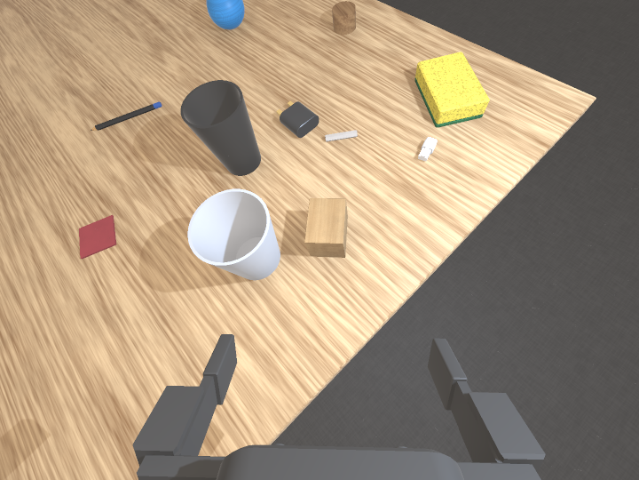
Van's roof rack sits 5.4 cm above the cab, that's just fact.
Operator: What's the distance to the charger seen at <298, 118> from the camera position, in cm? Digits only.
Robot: 44.3
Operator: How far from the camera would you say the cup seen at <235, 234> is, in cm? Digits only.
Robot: 37.4
